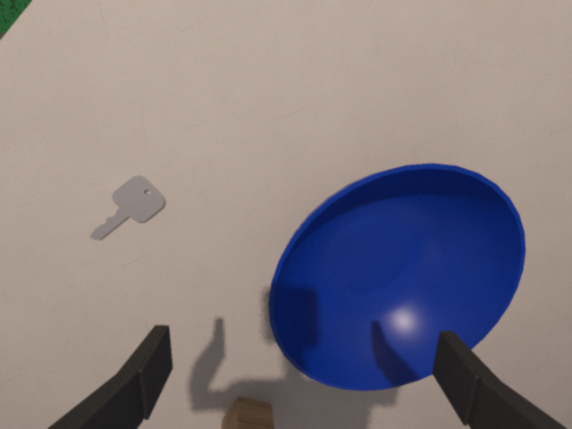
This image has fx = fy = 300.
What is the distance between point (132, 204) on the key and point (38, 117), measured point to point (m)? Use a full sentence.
Taking depth into account, point (132, 204) on the key and point (38, 117) are 0.072m apart.
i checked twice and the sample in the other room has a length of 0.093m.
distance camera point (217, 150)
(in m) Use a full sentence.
The distance from the camera to point (217, 150) is 0.2m.
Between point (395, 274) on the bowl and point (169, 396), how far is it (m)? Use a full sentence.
The Euclidean distance from point (395, 274) on the bowl to point (169, 396) measures 0.237m.
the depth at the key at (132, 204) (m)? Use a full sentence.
Measured from the camera, the key at (132, 204) is 0.202m away.
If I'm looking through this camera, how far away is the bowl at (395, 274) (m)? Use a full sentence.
The bowl at (395, 274) sits 0.259m from the camera.
